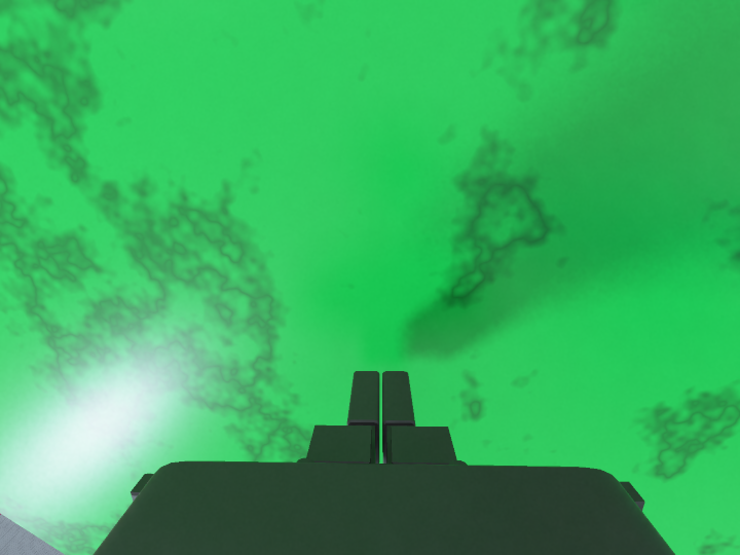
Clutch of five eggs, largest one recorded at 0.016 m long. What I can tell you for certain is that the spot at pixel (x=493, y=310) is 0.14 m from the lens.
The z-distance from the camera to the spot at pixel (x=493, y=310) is 0.14 m.
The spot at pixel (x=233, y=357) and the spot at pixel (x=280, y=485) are 0.098 m apart.
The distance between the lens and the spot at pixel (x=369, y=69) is 0.115 m.
